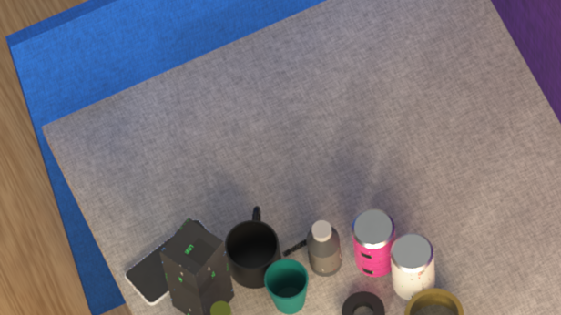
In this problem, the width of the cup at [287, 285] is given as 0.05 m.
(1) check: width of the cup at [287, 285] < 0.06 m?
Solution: yes
